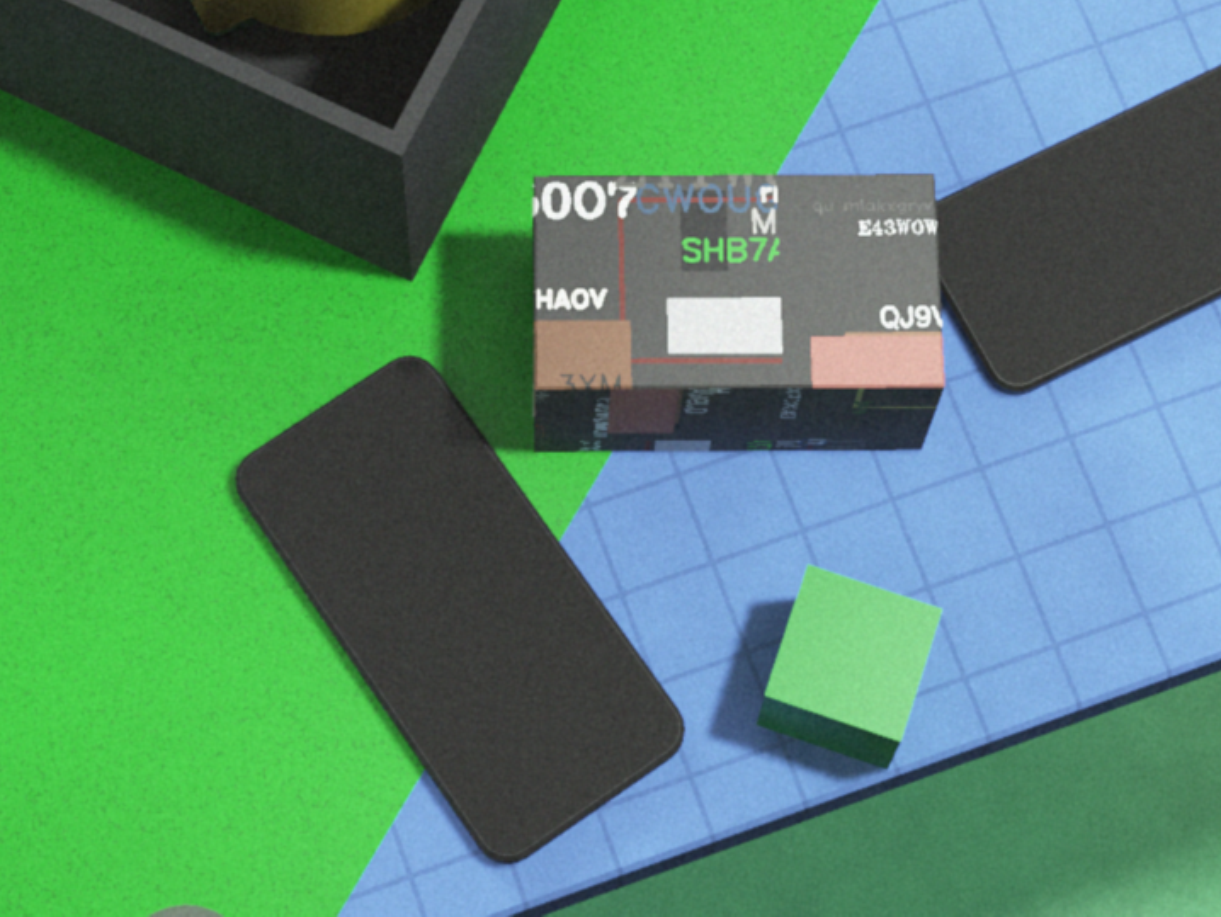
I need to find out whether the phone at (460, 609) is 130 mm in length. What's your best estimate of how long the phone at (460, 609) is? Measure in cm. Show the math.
Distance ≈ 119.0 cm
Edges: (322, 405), (598, 807)
Apparent span = √((598 − 322)² + (807 − 405)²) = 488 px
Focal length ≈ 3700 px
True span = distance × apparent span ÷ focal length = 119.0 × 488 ÷ 3700 = 15.7 cm
